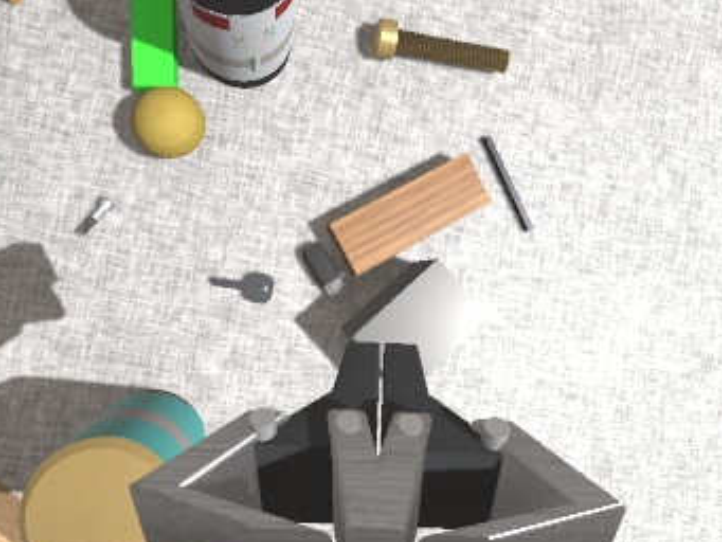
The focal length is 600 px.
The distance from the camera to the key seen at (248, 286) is 39 cm.
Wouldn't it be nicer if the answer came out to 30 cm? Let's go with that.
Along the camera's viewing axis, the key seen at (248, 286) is 39 cm out.
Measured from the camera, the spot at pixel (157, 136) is 35 cm away.
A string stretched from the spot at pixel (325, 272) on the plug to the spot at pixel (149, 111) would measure 14 cm.
